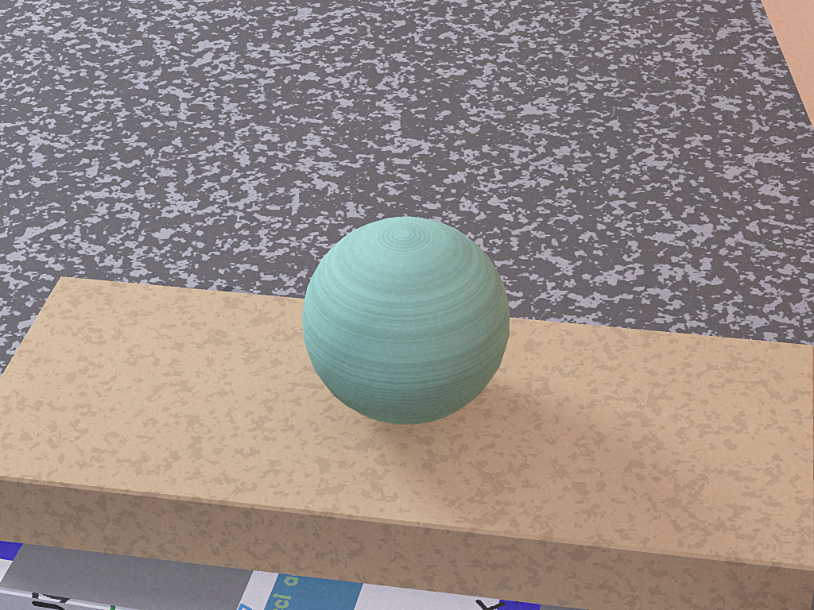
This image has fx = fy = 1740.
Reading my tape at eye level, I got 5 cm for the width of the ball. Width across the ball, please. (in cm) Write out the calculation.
True size = 5.0 cm, as given
No estimate is needed, so the answer is 5.0 cm.
